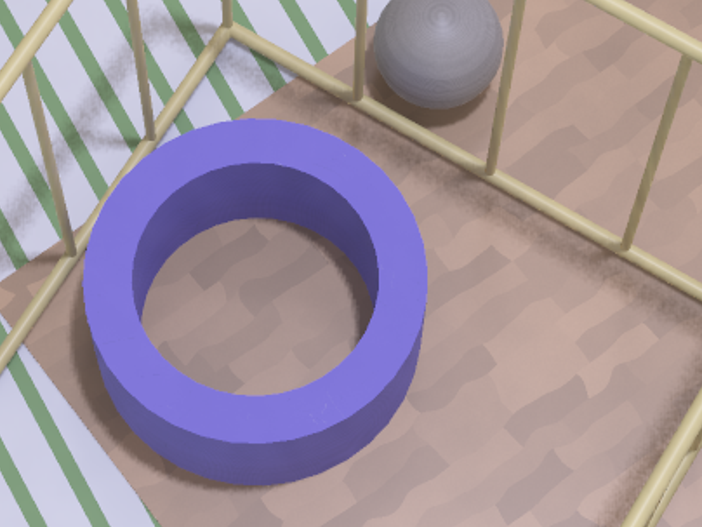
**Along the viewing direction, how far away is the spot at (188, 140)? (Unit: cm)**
About 81.9cm.

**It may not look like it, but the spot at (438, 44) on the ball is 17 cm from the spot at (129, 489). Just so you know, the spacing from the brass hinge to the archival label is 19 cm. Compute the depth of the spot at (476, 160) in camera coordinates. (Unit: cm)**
About 84.9cm.

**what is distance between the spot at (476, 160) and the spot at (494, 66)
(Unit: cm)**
About 3.2cm.

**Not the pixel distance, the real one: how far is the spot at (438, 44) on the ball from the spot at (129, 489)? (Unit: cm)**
17cm.

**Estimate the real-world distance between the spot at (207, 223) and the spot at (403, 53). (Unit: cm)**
About 8.3cm.

